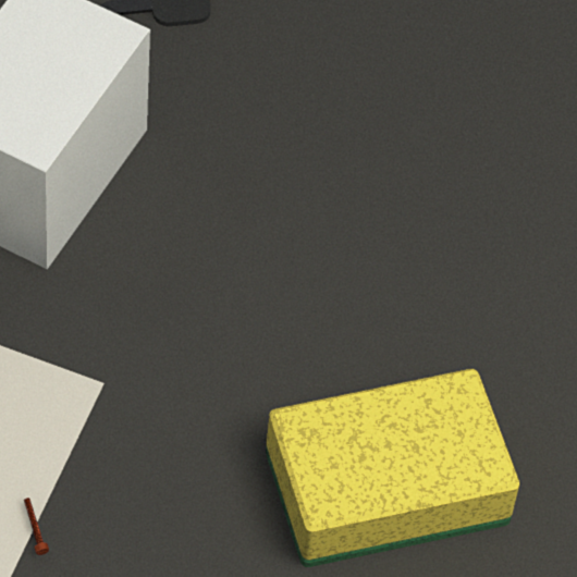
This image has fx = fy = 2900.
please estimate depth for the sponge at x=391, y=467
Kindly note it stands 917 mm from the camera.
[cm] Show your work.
Depth = 91.7 cm, as given
So the depth is 91.7 cm.
